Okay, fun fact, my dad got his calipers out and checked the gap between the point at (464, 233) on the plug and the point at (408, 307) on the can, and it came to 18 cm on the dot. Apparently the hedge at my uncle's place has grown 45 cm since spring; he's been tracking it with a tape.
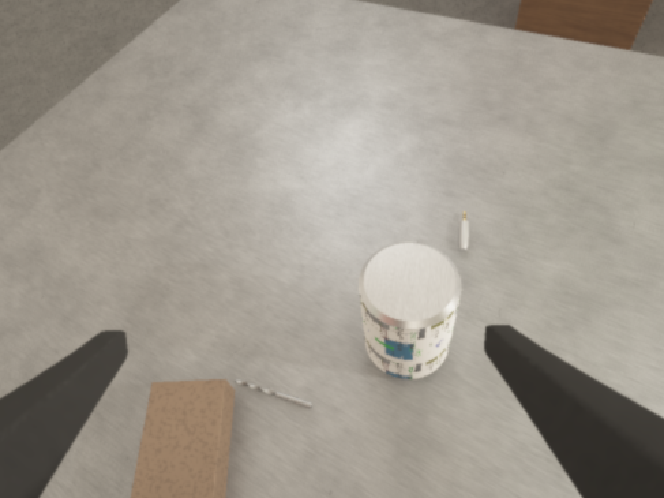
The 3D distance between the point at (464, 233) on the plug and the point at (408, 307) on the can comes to 18 cm.
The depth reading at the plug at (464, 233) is 50 cm.
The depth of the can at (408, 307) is 35 cm.
